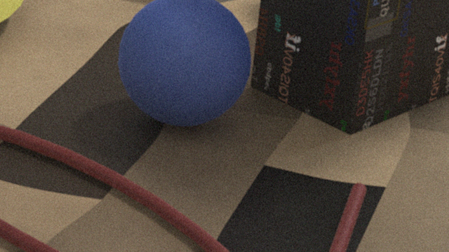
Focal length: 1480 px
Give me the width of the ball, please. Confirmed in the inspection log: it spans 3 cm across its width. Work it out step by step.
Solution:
True size ≈ 3.0 cm, as given
No estimate is needed, so the answer is 3.0 cm.
